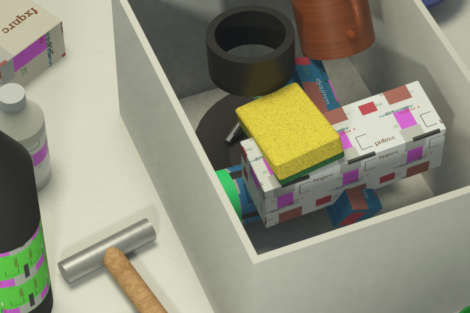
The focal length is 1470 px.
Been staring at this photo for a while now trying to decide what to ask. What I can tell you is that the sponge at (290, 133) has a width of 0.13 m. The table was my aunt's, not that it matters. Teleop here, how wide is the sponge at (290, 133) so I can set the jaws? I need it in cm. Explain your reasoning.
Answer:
Actual span ≈ 13.0 cm, as given
So the width is 13.0 cm.
